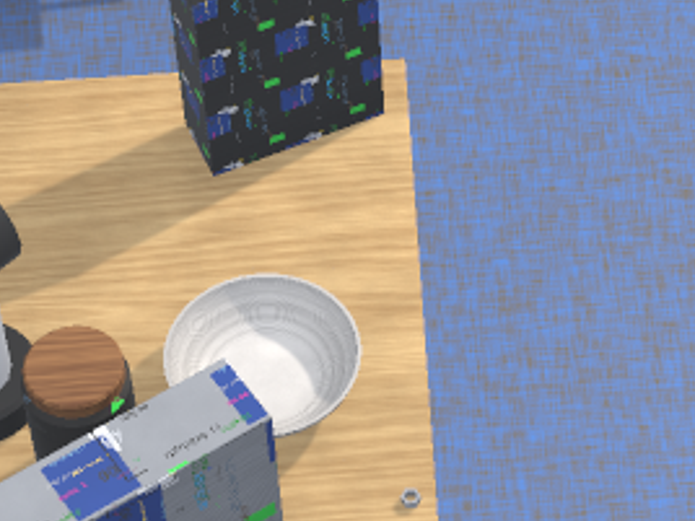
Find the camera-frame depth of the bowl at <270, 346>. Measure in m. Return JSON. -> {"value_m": 2.62}
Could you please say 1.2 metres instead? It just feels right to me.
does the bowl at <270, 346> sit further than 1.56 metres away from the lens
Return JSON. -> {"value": true}
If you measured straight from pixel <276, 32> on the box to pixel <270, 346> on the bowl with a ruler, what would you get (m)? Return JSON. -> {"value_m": 0.24}
